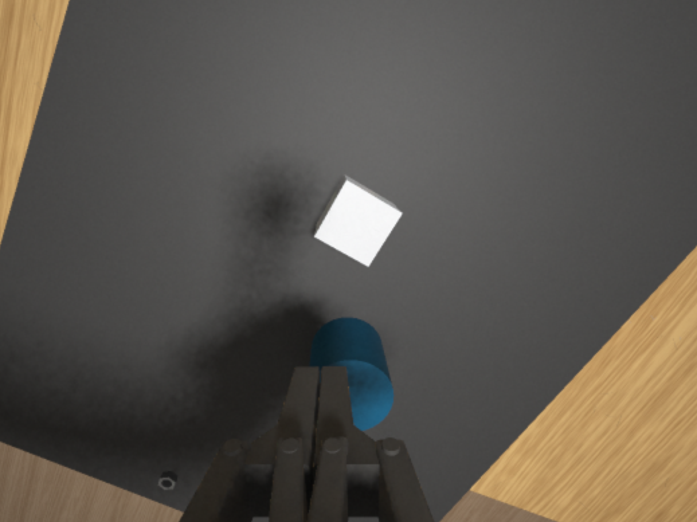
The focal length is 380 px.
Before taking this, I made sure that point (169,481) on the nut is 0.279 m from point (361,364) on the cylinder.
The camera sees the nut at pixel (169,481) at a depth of 0.384 m.
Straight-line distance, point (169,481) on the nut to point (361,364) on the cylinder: 0.279 m.
